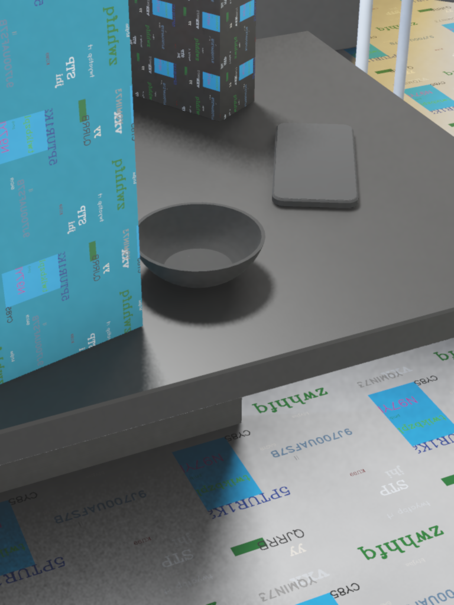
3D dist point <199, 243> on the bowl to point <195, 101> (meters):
0.262
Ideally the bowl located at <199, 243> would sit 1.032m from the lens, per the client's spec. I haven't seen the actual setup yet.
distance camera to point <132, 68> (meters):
1.184
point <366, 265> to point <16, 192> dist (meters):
0.318
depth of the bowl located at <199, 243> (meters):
0.943
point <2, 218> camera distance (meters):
0.735
